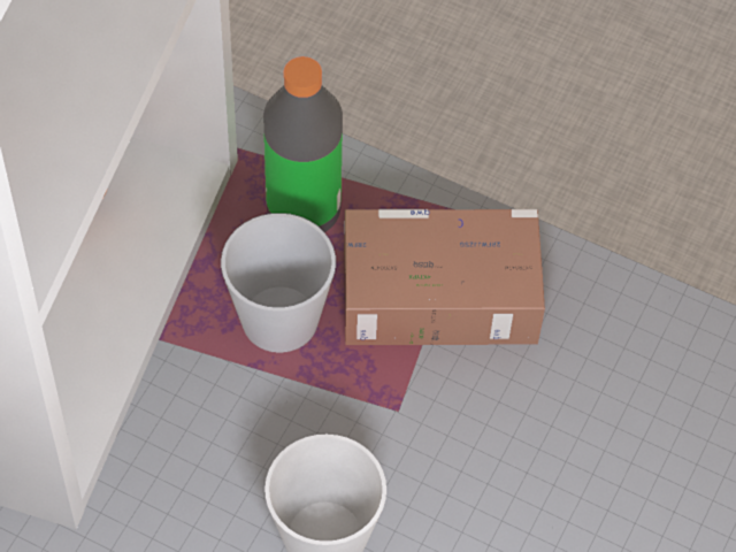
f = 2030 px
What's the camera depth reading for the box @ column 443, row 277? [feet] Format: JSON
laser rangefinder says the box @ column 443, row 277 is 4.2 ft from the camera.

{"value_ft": 4.2}

